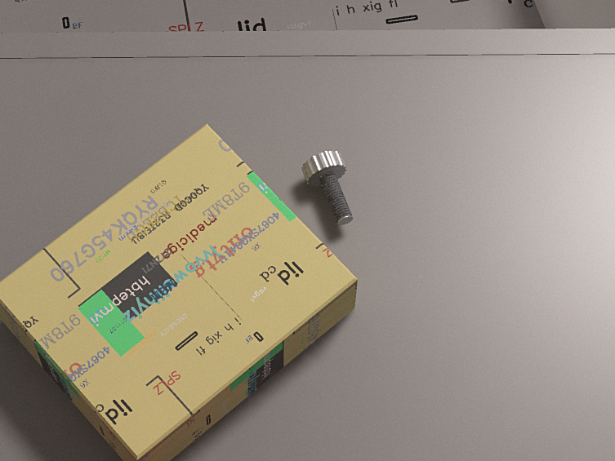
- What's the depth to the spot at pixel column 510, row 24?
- approx. 118.9 centimeters
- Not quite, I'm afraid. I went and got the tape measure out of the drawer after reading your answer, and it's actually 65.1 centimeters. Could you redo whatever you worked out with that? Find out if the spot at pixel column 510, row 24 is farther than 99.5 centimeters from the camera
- no
